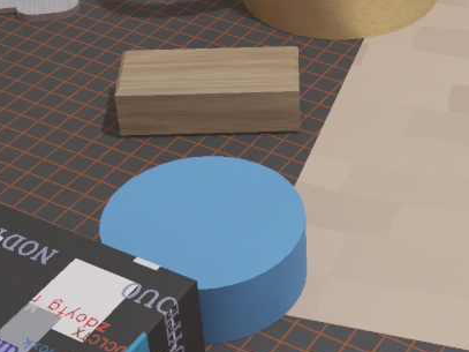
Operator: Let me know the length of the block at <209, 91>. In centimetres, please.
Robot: 6.1
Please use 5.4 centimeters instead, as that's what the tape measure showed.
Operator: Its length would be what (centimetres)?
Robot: 5.4
